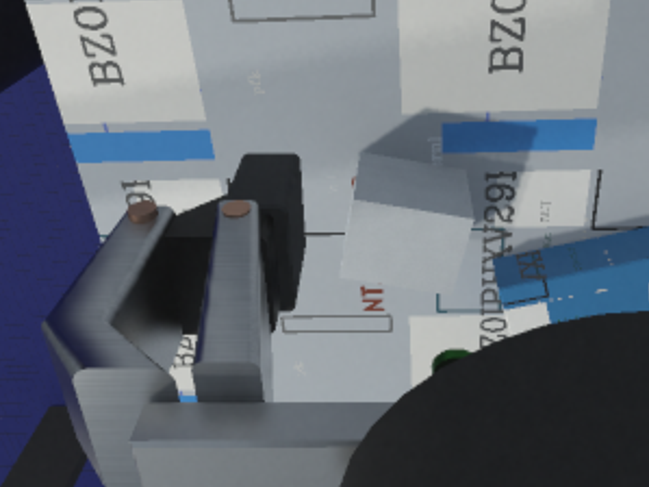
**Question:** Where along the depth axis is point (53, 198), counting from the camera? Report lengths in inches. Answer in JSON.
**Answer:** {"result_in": 49.4}

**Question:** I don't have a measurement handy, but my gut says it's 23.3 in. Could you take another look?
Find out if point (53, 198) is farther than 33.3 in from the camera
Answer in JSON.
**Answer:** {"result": true}

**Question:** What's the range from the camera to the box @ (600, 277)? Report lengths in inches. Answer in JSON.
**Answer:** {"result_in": 10.4}

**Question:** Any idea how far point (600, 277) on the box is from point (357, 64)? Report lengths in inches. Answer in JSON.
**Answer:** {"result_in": 5.5}

